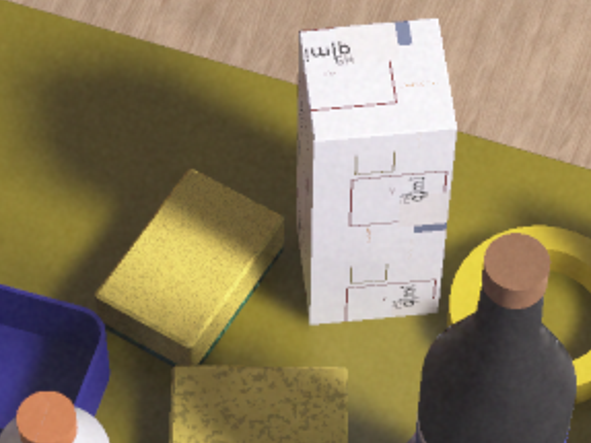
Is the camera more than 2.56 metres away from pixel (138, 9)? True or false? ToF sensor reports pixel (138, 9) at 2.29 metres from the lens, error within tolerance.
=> False.
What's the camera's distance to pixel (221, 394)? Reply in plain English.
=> 1.2 metres from the camera.
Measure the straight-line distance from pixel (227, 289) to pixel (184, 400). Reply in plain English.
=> Straight line: 0.06 metres.
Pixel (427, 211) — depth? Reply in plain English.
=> It's 1.17 metres away.
